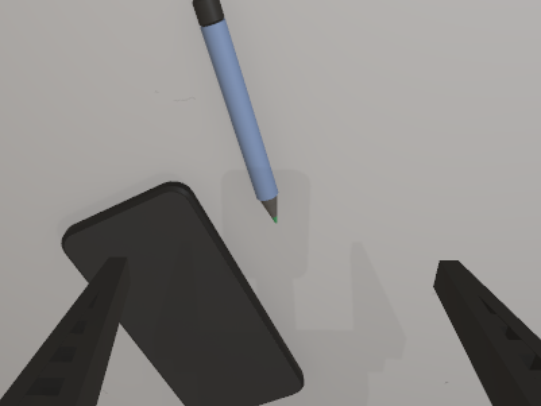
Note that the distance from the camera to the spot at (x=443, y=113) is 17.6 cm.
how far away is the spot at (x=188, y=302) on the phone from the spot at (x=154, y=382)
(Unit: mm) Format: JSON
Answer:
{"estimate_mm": 57}
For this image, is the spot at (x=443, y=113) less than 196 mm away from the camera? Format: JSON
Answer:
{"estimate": true}
